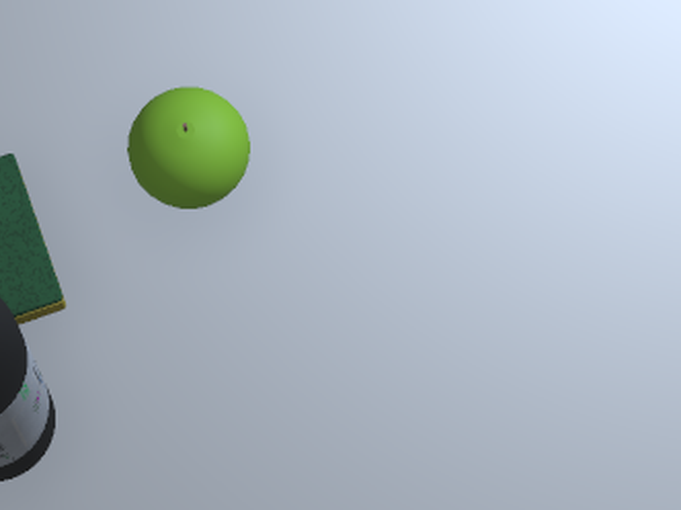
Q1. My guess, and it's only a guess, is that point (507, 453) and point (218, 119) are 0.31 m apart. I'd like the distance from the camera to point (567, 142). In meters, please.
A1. 1.71

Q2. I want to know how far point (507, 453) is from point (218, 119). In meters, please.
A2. 0.27

